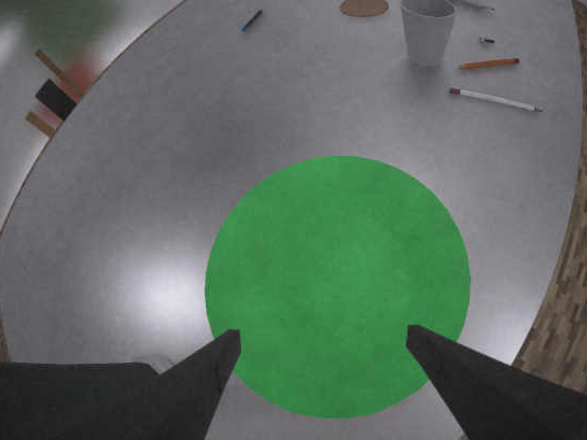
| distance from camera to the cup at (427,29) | 27 cm |
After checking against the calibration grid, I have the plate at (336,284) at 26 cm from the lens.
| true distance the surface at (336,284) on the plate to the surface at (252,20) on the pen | 57 cm |
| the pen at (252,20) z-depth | 50 cm |
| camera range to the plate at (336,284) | 26 cm |
